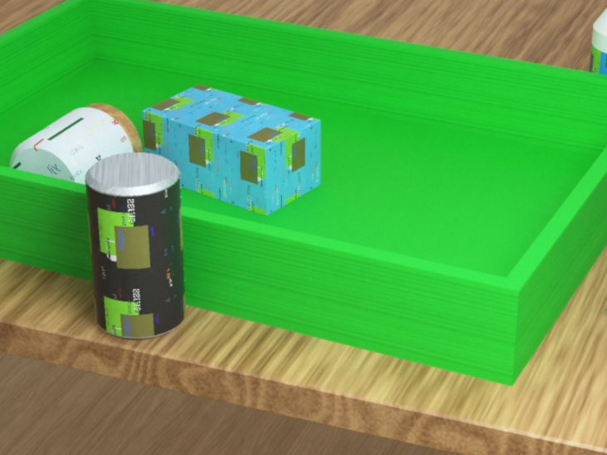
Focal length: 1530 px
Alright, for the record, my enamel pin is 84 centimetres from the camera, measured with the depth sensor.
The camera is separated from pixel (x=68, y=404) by 216 centimetres.
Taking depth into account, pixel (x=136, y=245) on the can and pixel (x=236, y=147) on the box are 22 centimetres apart.
